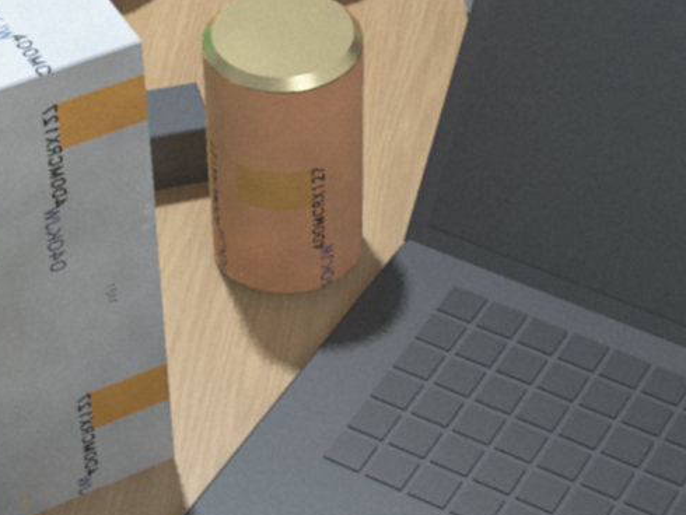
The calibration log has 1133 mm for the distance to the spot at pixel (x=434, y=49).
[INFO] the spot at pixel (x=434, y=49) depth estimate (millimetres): 1133
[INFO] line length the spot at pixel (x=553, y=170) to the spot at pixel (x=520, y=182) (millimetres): 16
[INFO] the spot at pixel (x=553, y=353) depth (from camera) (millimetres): 971
